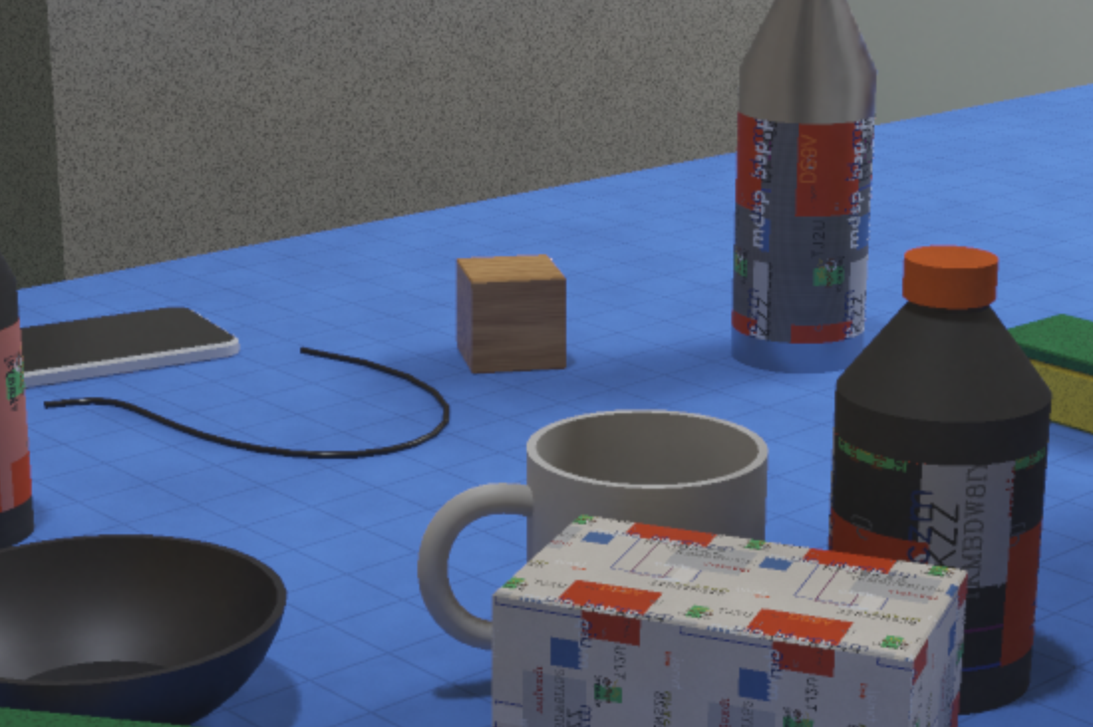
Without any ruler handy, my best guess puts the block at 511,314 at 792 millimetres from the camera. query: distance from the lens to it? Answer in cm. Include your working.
Real size ≈ 5.1 cm
Edge pixels: (458, 315), (566, 312)
Size in pixels = √((566 − 458)² + (315 − 312)²) = 108 px
Focal length ≈ 2310 px
Distance = focal length × real size / size in pixels = 2310 × 5.1 / 108 = 109.1 cm
